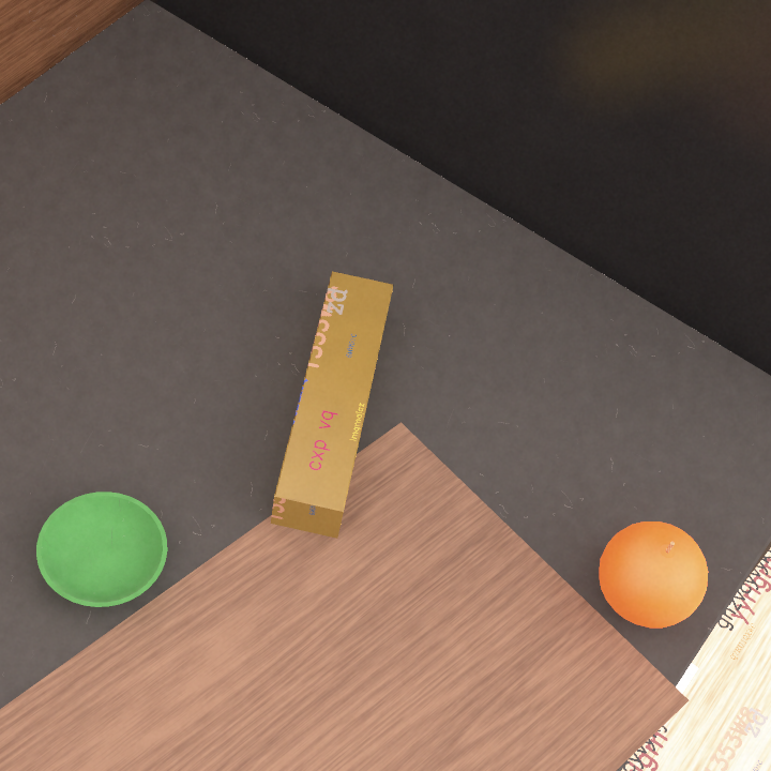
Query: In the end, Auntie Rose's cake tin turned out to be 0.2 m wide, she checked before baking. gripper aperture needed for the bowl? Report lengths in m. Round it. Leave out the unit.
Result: 0.08
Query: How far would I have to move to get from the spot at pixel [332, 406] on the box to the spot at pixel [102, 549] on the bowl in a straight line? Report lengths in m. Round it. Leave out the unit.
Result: 0.18
